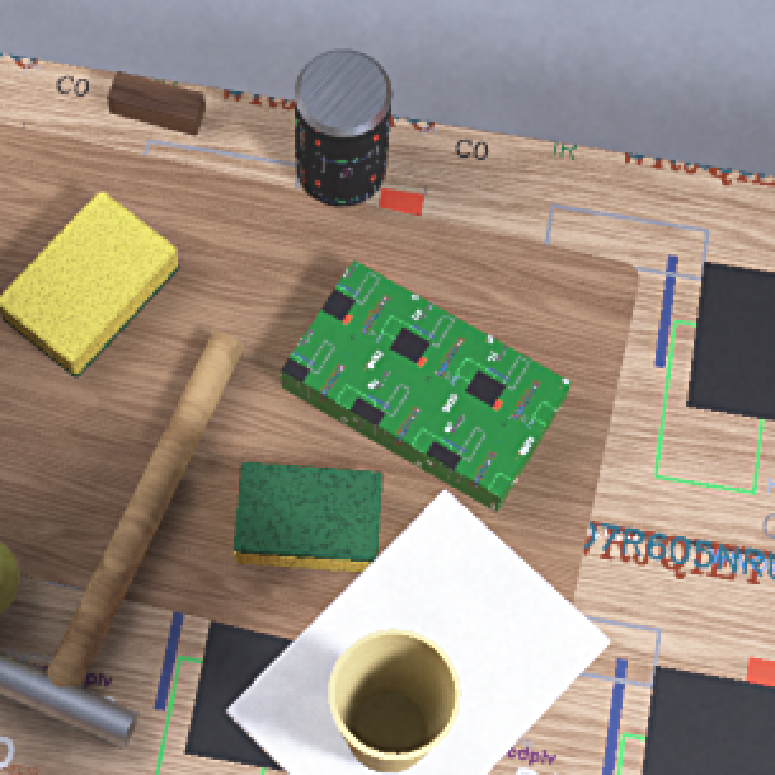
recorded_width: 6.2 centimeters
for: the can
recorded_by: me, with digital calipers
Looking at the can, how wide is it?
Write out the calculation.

Real span = 6.2 cm (as stated)
Answer: 6.2 cm
